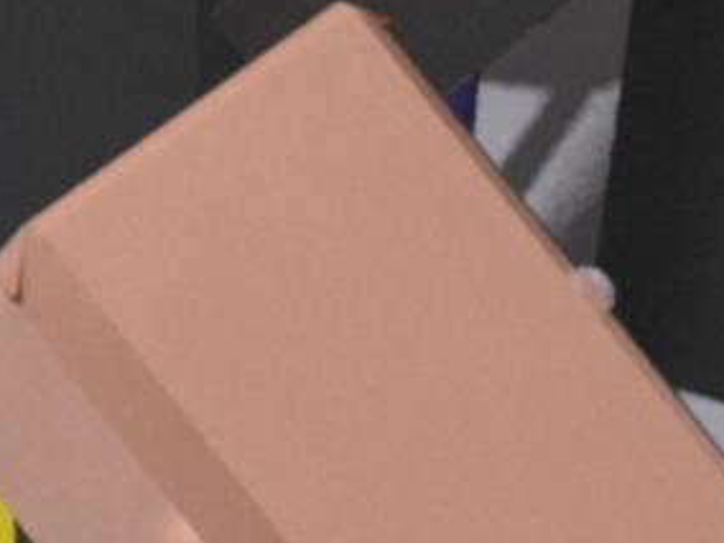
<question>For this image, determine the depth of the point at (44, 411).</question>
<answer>Somewhere near 9.4in.</answer>
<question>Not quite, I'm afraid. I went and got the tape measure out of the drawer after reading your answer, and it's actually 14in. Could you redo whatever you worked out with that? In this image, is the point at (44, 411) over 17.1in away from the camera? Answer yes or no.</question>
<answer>no</answer>
